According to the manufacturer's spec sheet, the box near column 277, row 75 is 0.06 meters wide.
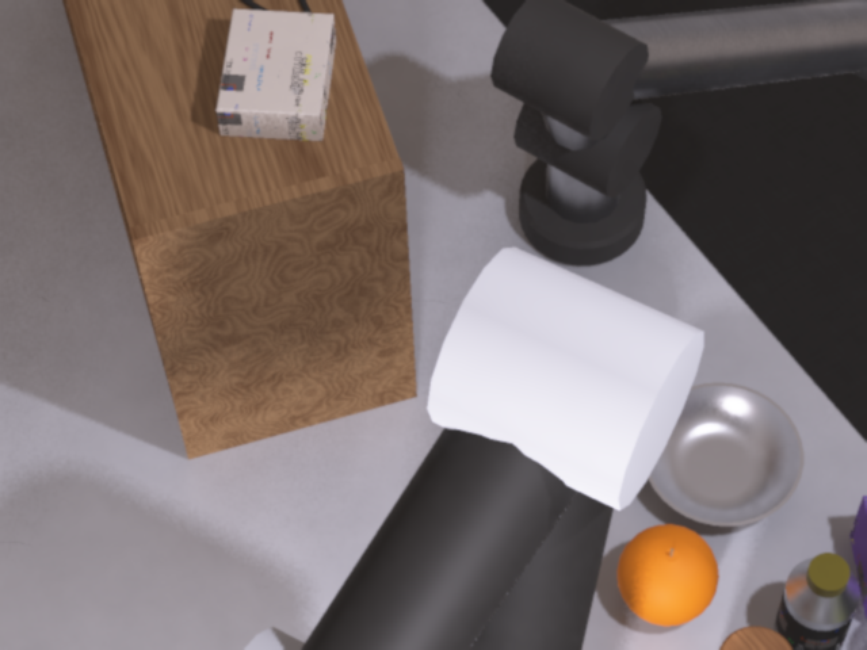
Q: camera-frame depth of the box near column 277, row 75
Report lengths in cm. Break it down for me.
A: Actual span ~ 6.0 cm (given)
Edges: (223, 71), (330, 77)
Span in pixels = sqrt((330 - 223)**2 + (77 - 71)**2) = 107 px
Focal length ~ 2170 px
Depth = focal length * actual span / span in pixels = 2170 * 6.0 / 107 = 121.7 cm
